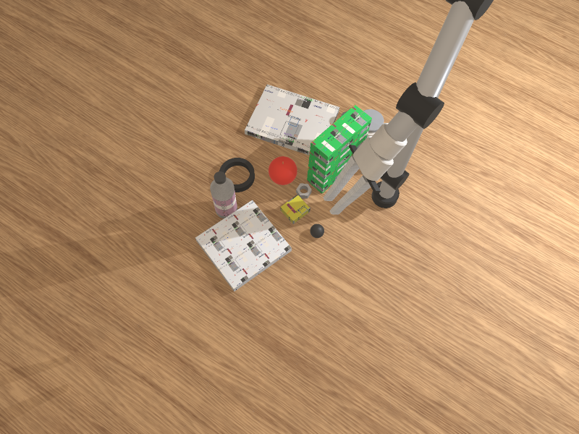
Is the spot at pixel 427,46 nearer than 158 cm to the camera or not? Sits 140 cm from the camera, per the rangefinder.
Yes
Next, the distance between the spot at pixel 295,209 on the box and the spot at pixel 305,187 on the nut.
Roughly 6.5 cm
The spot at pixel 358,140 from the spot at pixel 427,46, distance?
Roughly 43.8 cm
